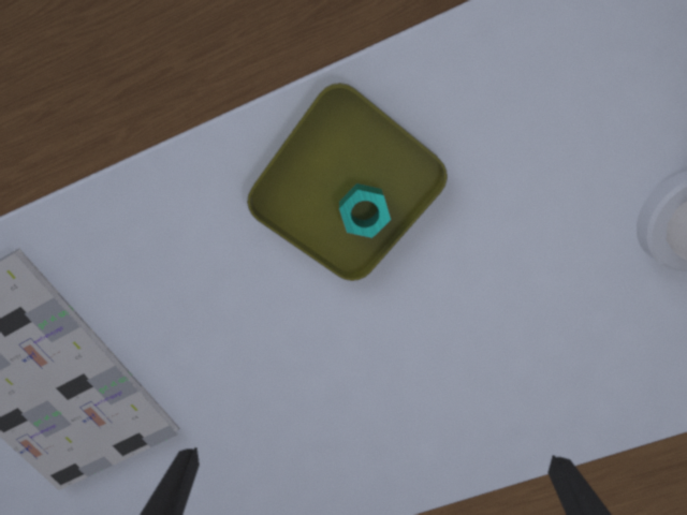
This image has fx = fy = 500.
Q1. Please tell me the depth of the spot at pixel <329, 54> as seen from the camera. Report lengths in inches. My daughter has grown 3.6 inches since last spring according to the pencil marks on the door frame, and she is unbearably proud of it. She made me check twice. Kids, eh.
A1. 39.5 inches

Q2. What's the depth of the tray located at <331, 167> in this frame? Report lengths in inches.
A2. 16.7 inches

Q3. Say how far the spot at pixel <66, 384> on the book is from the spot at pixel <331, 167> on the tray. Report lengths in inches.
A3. 13.7 inches

